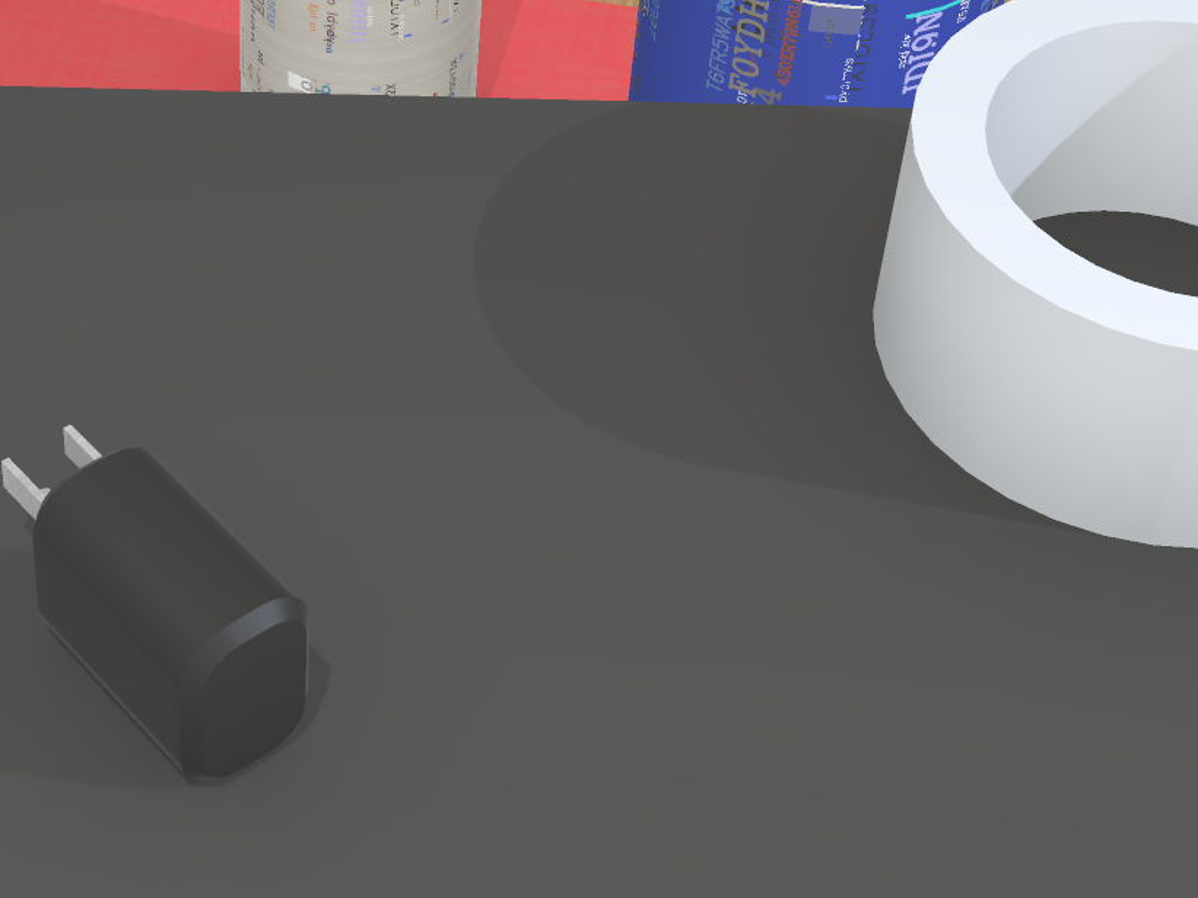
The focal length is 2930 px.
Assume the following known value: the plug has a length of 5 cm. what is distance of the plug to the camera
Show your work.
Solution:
Actual size = 5.0 cm (from the question)
Edges: (56, 485), (287, 734)
Apparent size = √((287 − 56)² + (734 − 485)²) = 340 px
Depth = focal length × actual size / apparent size = 2930 × 5.0 / 340 = 43.1 cm
